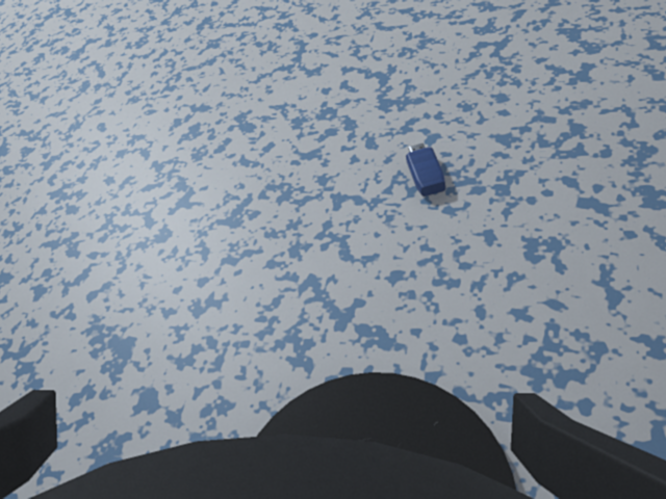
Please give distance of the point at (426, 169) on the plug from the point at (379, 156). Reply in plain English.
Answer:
Roughly 3.4 centimeters in a straight line.
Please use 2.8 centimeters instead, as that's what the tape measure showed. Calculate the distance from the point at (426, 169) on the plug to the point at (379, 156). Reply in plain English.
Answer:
I get 2.8 centimeters.
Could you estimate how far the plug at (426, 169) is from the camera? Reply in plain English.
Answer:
26.2 centimeters.
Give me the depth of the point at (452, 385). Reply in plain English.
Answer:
Depth: 20.7 centimeters.
